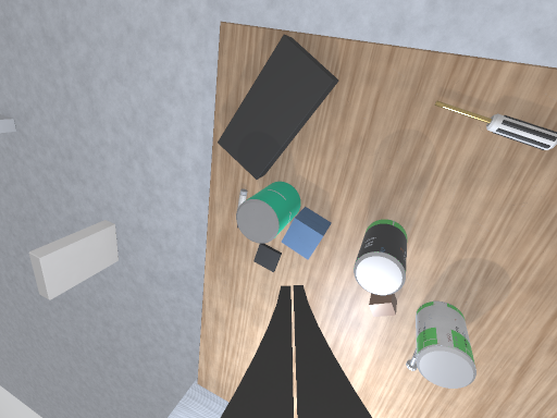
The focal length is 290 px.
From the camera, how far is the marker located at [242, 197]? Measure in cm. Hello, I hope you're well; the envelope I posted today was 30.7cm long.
roughly 56.3cm
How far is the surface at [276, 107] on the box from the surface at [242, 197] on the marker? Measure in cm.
roughly 18.7cm
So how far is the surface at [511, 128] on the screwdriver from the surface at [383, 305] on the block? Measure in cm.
roughly 31.2cm
